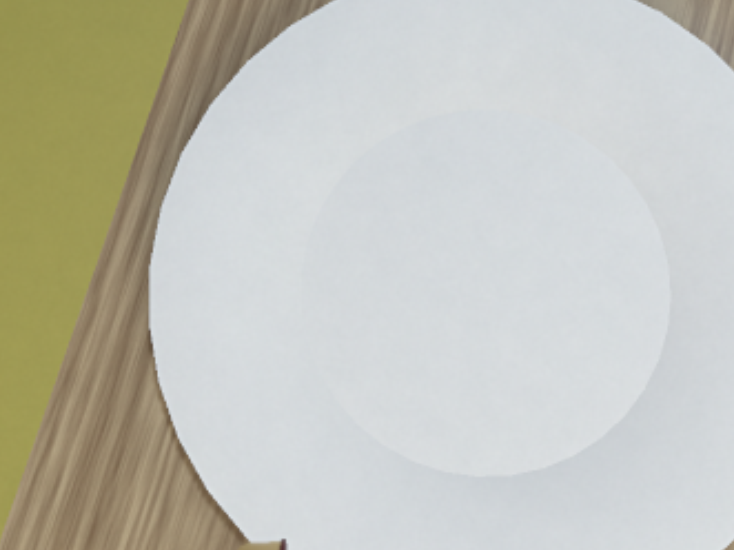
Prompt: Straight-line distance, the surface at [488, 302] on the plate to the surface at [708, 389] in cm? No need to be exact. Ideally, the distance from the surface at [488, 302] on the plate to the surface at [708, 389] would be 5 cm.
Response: 6 cm

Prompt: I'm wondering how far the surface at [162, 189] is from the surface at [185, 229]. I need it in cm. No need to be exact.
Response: 2 cm

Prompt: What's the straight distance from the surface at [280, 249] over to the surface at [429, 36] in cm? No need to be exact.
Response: 7 cm

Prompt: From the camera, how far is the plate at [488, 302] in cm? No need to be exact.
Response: 25 cm

